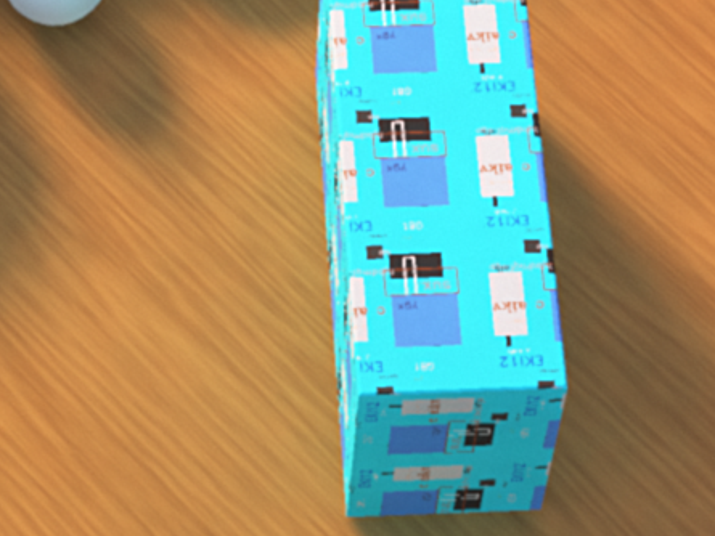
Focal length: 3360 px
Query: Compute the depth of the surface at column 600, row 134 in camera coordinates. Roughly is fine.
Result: Roughly 48 inches.
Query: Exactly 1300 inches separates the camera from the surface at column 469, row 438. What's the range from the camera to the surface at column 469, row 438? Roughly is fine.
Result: About 43 inches, going by the photo. Is 1300 inches a typo?
